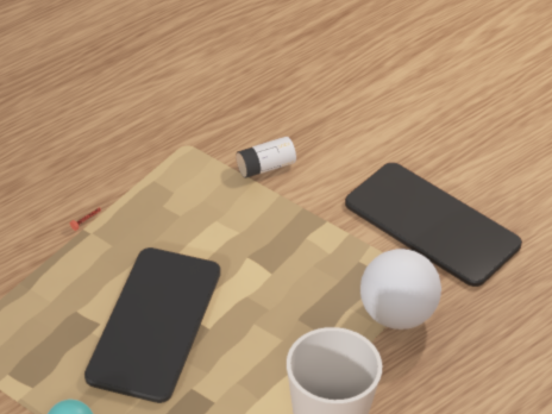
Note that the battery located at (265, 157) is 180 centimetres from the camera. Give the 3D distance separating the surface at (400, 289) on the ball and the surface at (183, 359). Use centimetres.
Around 25.5 centimetres.

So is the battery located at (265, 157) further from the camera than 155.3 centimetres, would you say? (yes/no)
Yes.

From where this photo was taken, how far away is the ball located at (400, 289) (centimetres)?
Around 158.8 centimetres.

